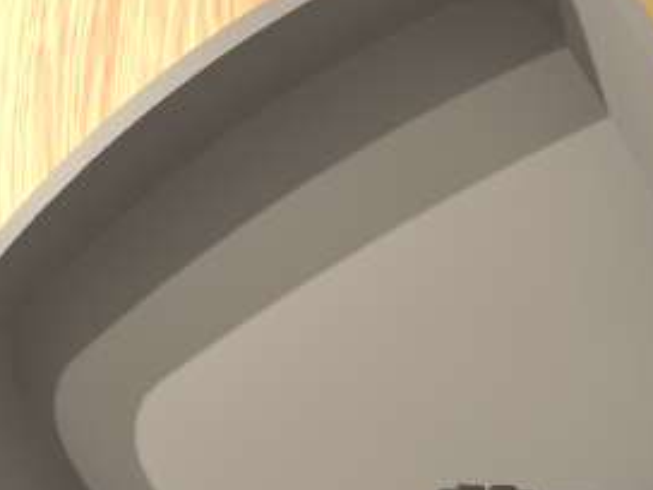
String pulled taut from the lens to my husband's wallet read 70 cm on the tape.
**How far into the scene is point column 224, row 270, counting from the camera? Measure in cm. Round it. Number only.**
16

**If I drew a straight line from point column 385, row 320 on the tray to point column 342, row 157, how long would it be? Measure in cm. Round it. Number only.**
5

